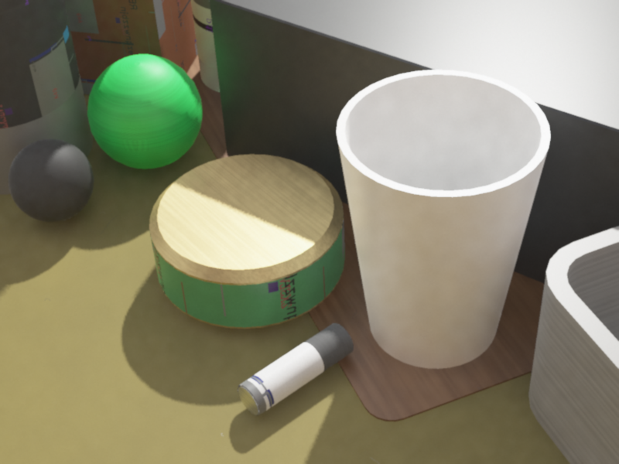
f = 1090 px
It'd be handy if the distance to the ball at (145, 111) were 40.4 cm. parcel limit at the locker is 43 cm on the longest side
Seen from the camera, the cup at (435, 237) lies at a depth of 38.7 cm.
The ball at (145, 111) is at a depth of 51.7 cm.
